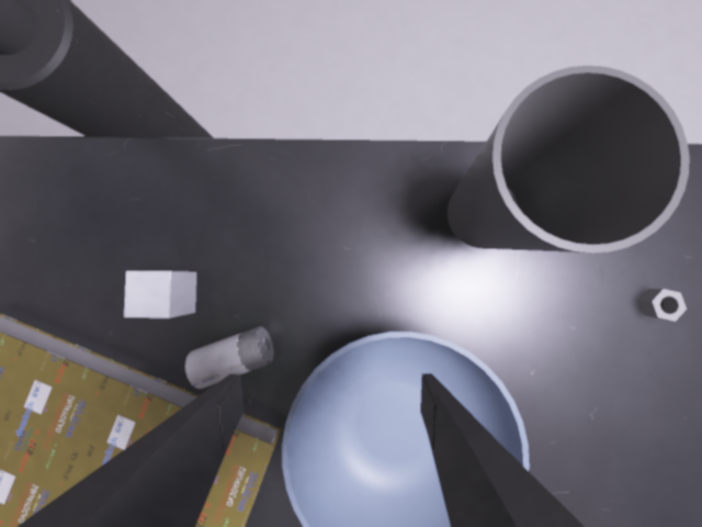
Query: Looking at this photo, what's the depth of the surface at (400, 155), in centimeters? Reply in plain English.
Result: That's 21.3 cm.
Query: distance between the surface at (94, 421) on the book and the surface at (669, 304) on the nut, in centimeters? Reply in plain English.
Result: Straight line: 39.7 cm.
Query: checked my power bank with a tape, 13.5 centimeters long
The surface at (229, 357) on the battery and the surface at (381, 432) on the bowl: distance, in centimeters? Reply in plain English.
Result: Around 11.5 cm, point to point.
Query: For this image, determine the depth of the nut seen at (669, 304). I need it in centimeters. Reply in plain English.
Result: Its depth is about 19.7 cm.
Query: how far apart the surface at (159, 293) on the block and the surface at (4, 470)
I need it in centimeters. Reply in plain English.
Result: Roughly 16 cm.
